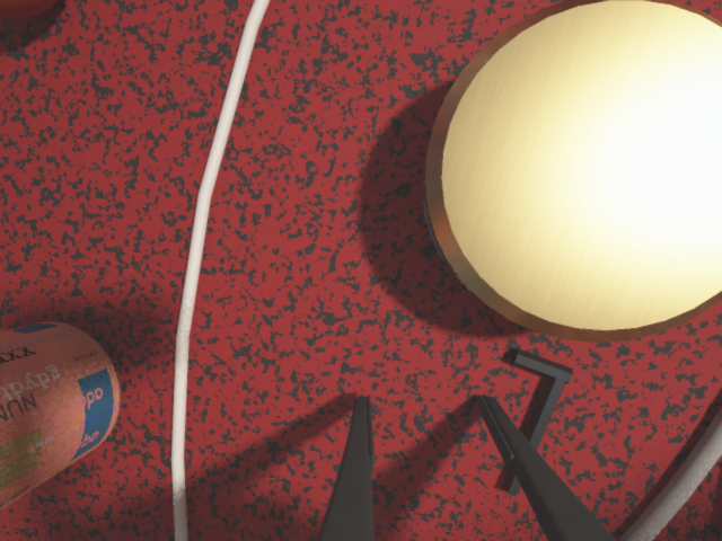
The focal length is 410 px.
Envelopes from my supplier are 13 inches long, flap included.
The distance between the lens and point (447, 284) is 5.4 inches.
